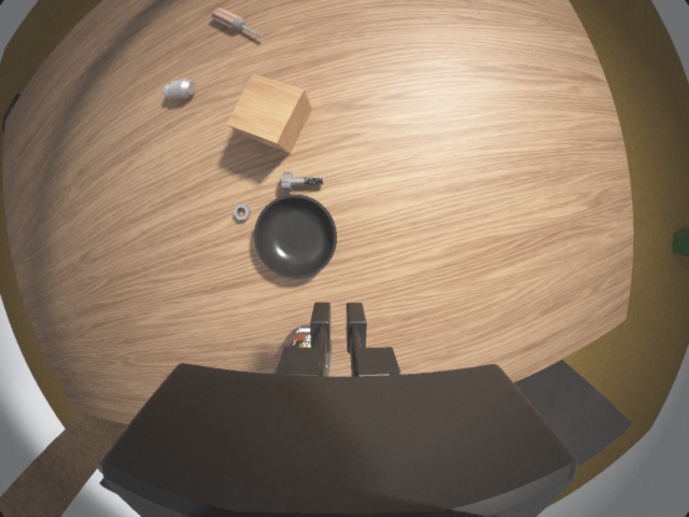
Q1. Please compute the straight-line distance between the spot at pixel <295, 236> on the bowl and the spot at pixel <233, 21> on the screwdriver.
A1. 28 cm.

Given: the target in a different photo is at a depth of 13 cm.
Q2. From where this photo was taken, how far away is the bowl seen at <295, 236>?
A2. 27 cm.

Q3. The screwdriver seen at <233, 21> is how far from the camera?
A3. 21 cm.

